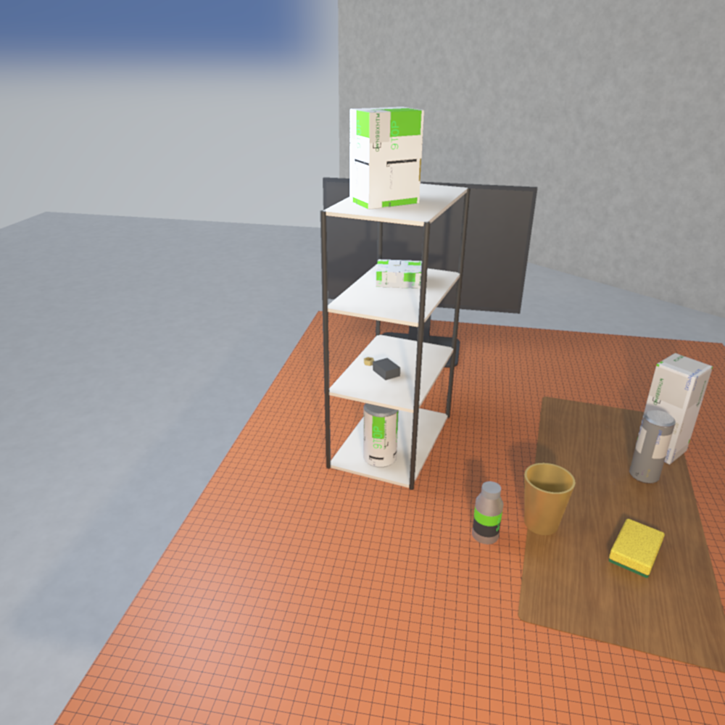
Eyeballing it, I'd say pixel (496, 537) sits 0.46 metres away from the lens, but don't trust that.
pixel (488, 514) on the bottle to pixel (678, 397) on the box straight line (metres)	0.461
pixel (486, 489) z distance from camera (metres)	0.975
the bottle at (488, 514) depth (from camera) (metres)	0.977
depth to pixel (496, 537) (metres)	1.008
